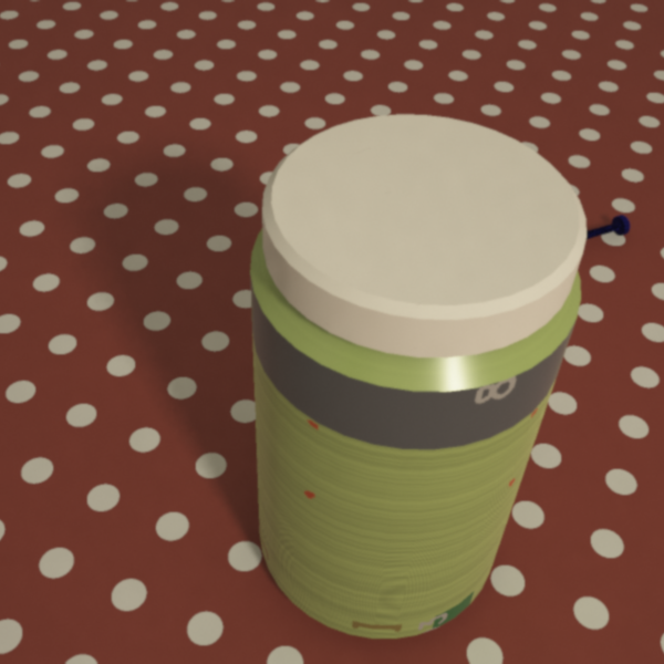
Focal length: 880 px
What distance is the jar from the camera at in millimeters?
182 mm from the camera.

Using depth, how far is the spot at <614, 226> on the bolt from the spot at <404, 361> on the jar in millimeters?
roughly 261 mm

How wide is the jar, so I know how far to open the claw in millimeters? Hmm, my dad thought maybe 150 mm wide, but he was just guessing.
Something like 71 mm.

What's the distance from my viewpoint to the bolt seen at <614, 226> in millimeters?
Close to 407 mm.

